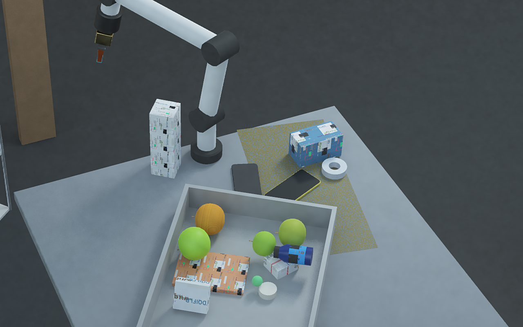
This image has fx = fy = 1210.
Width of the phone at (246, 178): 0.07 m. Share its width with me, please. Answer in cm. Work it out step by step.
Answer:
Real size: about 7.0 cm (from the question)
Answer: 7.0 cm
